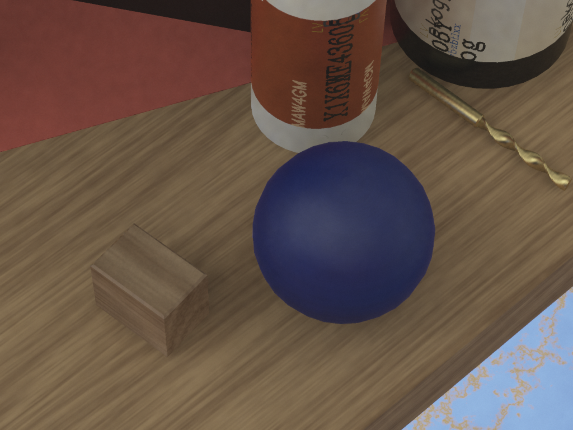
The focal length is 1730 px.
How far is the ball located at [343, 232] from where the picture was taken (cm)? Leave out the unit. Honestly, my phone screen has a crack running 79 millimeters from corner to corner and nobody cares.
51.1
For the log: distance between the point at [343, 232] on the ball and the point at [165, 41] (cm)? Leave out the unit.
13.8
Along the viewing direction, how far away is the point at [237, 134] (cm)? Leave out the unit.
59.5
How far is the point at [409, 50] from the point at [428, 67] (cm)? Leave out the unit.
0.9
